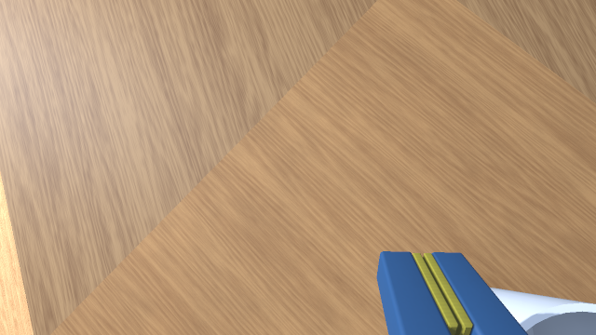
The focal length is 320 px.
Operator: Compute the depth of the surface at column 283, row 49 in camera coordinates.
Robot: Approx. 229 mm
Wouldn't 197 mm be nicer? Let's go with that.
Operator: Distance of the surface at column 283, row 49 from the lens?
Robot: Approx. 229 mm
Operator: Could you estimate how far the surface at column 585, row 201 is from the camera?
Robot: Approx. 195 mm
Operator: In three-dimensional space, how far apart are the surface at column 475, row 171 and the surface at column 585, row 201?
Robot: Approx. 65 mm
